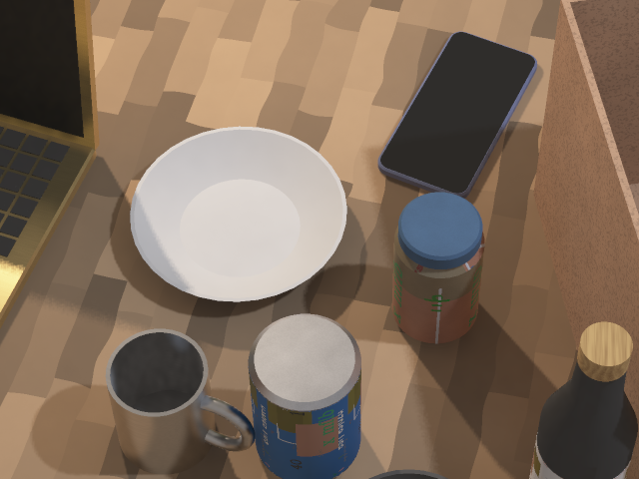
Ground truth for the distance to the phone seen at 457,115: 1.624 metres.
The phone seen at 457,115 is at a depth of 1.624 metres.
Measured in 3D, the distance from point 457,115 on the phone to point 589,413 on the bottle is 0.47 metres.
